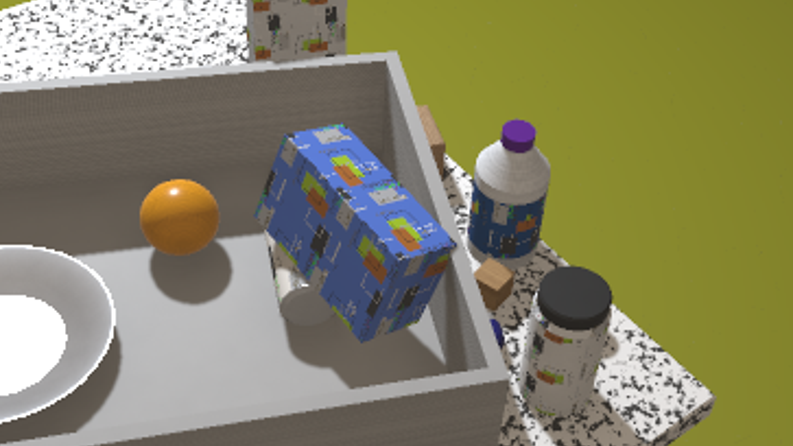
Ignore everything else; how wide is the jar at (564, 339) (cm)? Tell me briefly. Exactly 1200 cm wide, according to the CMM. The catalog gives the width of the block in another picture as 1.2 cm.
About 6.1 cm, going by the photo. Is 1200 cm a typo?
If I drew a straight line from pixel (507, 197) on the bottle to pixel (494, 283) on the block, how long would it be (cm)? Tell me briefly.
approx 7.8 cm
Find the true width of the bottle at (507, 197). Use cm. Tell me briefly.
It's about 6.7 cm across.
